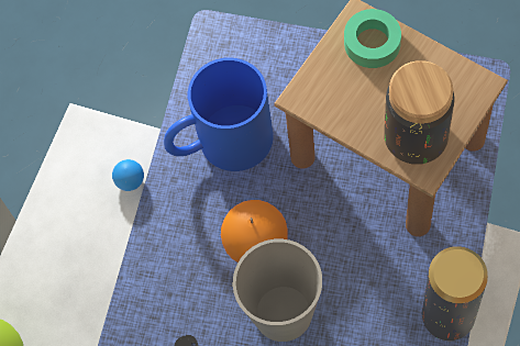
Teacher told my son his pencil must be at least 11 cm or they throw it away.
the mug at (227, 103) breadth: 9 cm.
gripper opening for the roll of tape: 5 cm.
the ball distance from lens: 126 cm.
